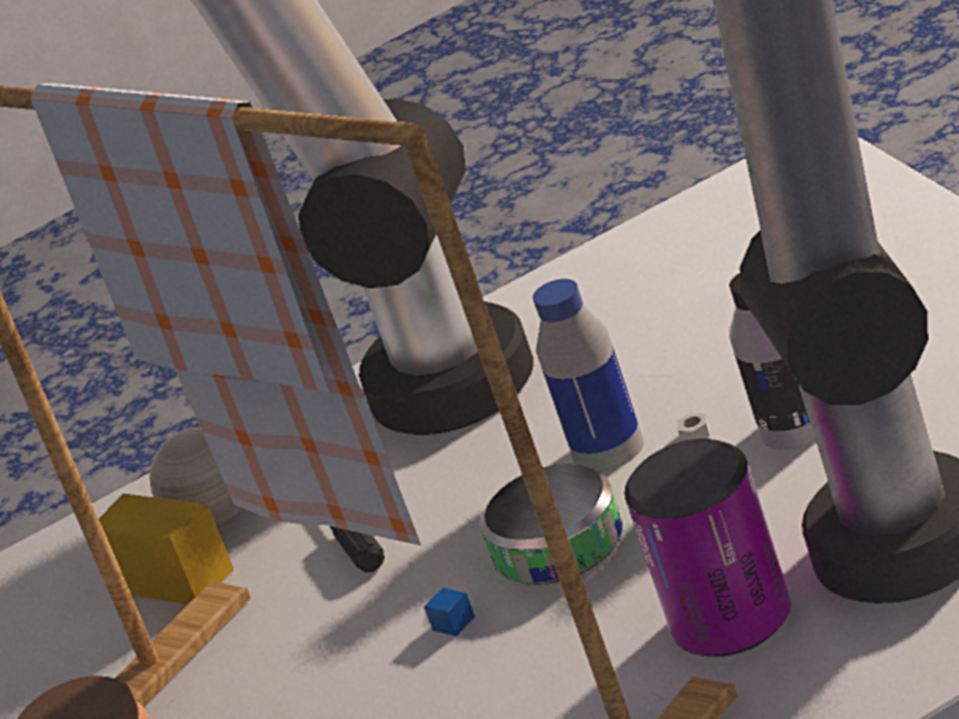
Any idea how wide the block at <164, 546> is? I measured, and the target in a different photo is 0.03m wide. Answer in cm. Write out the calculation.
Depth ≈ 221.0 cm
Edge pixels: (119, 564), (213, 523)
Size in the image = √((213 − 119)² + (564 − 523)²) = 103 px
Focal length ≈ 3460 px
Real size = depth × size in the image ÷ focal length = 221.0 × 103 ÷ 3460 = 6.6 cm
